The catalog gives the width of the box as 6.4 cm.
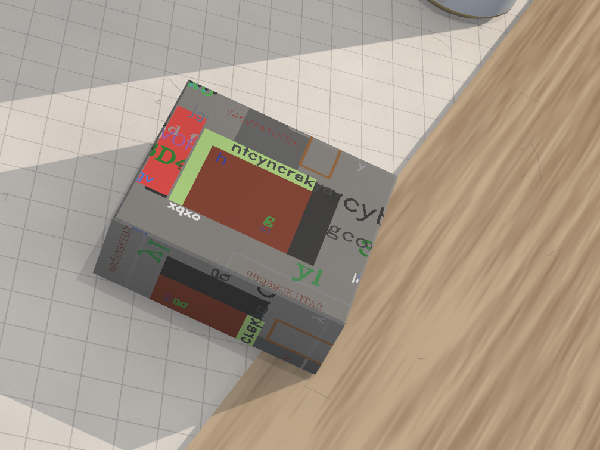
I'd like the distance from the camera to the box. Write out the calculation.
Actual span = 6.4 cm, as given
Edge pixels: (136, 174), (361, 277)
Apparent span = sqrt((361 - 136)^2 + (277 - 174)^2) = 247 px
Focal length ≈ 1450 px
Depth = focal length * actual span / apparent span = 1450 * 6.4 / 247 = 37.6 cm
